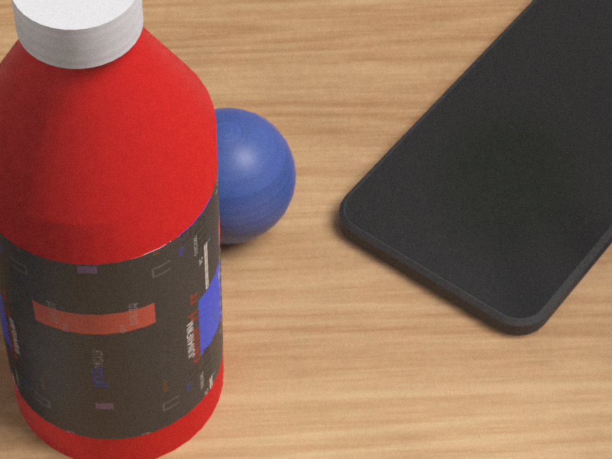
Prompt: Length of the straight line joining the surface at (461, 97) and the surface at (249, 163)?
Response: around 9.5 cm

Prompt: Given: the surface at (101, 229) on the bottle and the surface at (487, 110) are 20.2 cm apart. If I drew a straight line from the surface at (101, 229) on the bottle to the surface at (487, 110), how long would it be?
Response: 20.2 cm

